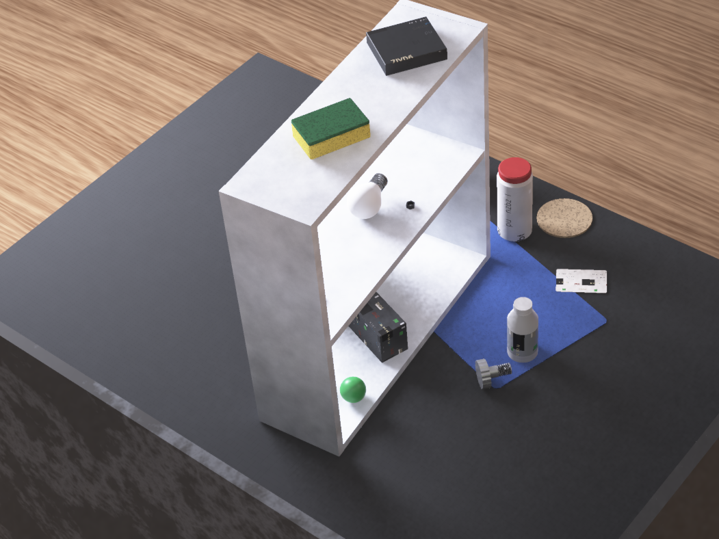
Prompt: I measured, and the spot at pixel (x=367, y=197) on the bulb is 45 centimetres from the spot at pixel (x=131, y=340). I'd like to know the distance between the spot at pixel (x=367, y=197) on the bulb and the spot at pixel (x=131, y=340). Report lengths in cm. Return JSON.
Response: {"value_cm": 45}

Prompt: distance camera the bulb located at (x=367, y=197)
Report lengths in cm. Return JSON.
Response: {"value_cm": 209}

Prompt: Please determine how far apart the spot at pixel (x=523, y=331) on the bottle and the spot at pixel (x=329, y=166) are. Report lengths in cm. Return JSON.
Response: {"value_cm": 44}

